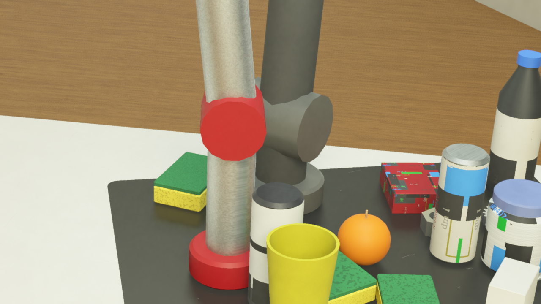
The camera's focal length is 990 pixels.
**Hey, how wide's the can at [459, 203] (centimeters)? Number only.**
5.3

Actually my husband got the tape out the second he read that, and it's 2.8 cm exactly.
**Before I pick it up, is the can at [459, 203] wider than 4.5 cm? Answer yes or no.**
no

